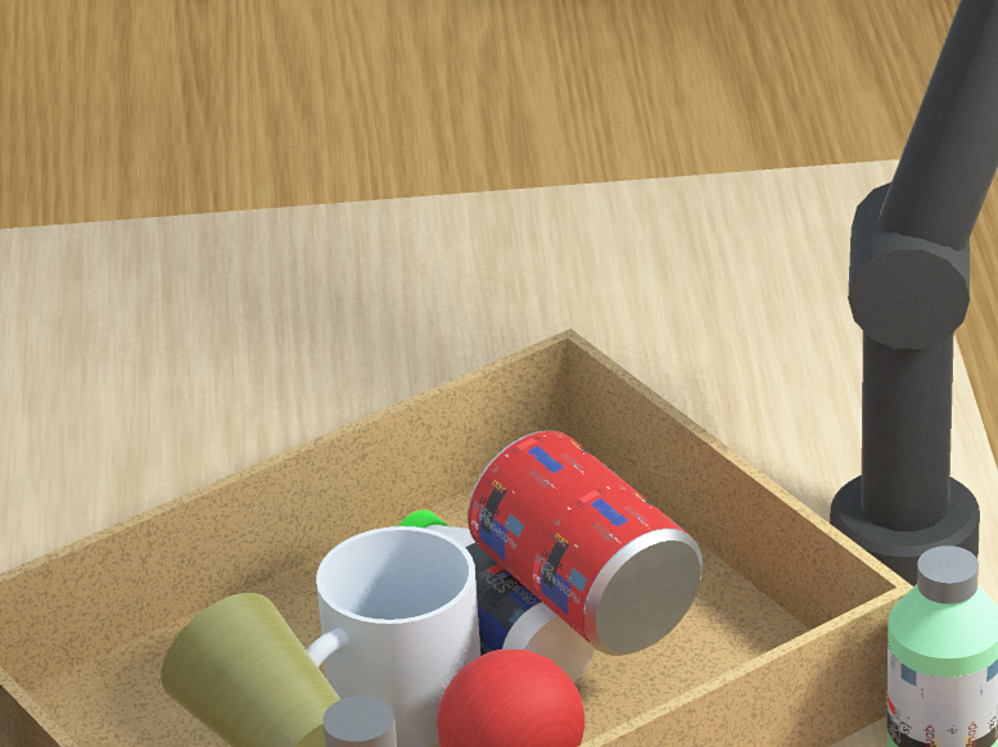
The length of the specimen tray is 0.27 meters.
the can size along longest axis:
0.13 meters
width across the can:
0.07 meters
